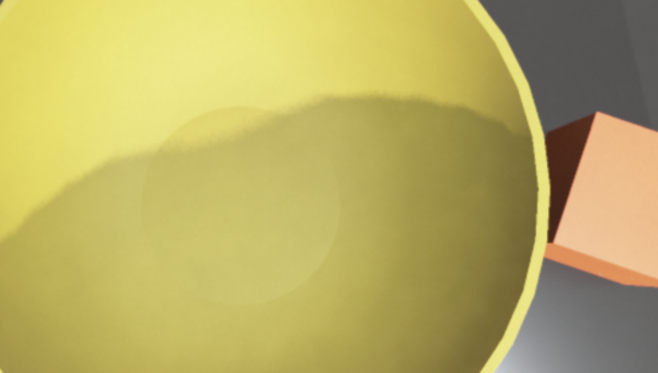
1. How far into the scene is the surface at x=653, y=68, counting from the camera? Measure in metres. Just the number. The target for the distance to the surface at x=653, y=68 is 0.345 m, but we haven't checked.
0.314
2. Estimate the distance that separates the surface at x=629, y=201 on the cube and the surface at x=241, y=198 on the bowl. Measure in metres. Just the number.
0.121
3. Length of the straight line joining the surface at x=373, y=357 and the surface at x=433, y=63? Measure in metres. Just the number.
0.093
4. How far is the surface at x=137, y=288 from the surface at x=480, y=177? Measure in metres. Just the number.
0.117
